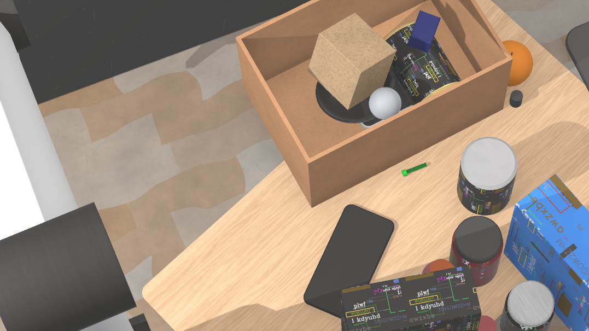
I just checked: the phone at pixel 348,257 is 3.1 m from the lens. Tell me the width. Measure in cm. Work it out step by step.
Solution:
Depth = 310.0 cm (given)
Opposite edges: (324, 250), (373, 273)
Span in the image = √((373 − 324)² + (273 − 250)²) = 54 px
Focal length ≈ 1740 px
Real span = depth × span in the image / focal length = 310.0 × 54 / 1740 = 9.6 cm
